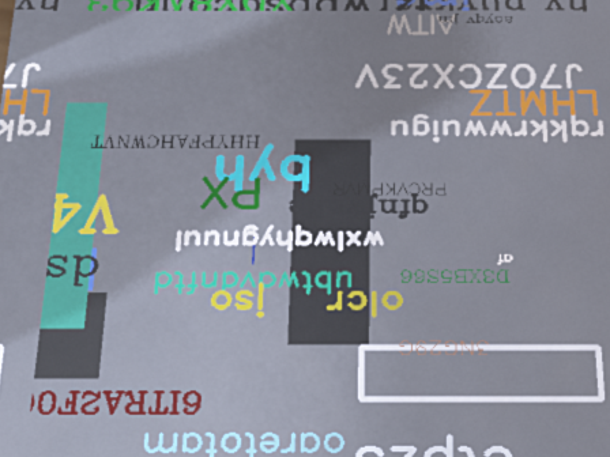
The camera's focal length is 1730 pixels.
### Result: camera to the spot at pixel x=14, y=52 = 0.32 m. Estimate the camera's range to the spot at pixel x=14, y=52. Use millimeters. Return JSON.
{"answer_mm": 320}

